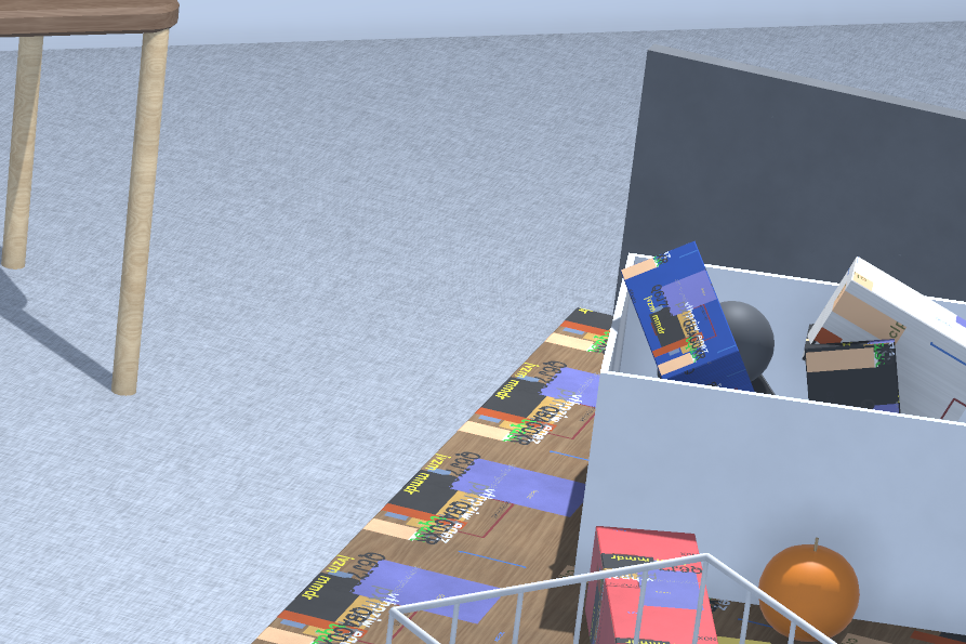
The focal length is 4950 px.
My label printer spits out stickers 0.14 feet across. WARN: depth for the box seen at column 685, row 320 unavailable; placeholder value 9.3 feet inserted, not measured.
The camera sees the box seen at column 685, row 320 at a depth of 12.3 feet.
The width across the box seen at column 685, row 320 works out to 0.2 feet.
